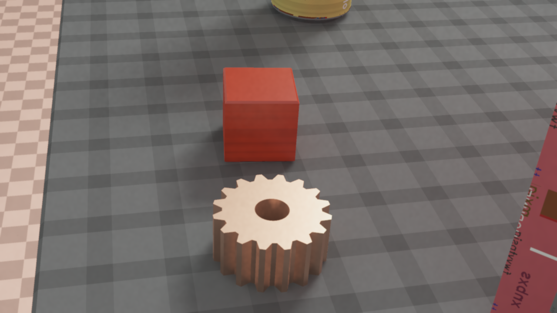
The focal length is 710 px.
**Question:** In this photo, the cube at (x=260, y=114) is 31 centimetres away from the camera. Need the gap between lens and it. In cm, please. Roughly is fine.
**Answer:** According to the information above, 31 centimetres.

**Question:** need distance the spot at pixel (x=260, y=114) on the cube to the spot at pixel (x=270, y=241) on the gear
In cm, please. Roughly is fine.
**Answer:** It comes to 8 centimetres.

